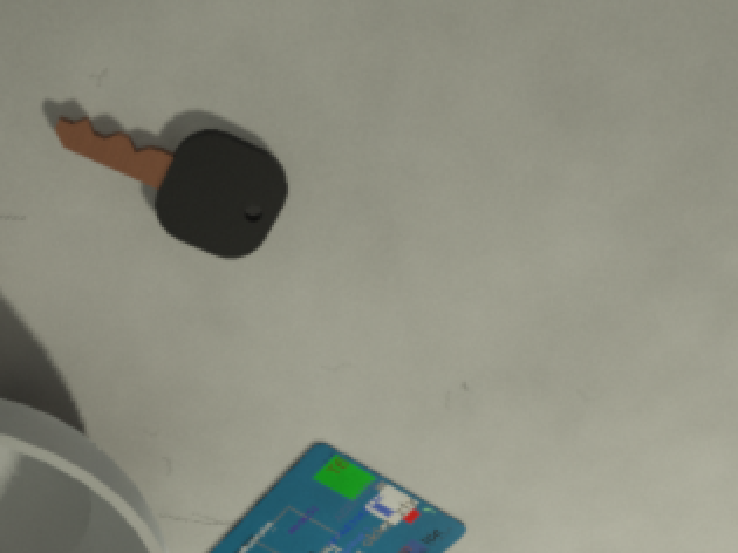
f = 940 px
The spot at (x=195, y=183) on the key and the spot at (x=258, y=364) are 51 millimeters apart.
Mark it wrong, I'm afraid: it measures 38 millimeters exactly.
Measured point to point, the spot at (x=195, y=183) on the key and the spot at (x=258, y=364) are 38 millimeters apart.
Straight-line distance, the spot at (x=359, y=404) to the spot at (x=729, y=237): 69 millimeters.
